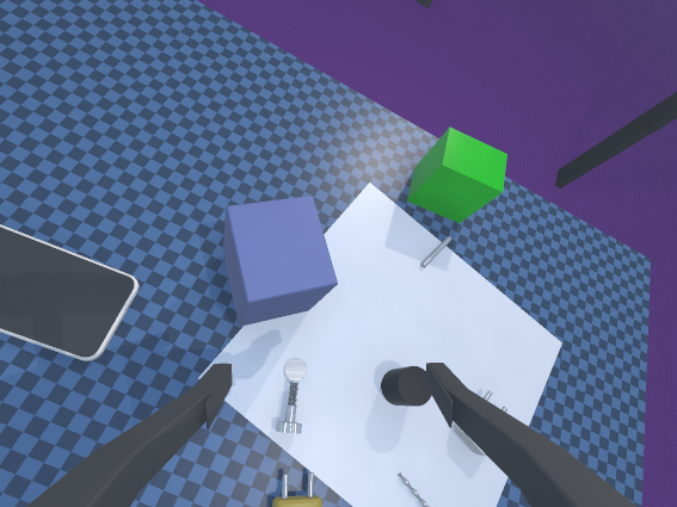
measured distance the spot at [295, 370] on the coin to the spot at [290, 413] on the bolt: 1.4in
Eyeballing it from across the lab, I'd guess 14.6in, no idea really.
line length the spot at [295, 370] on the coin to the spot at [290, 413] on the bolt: 1.4in
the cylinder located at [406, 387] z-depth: 11.9in
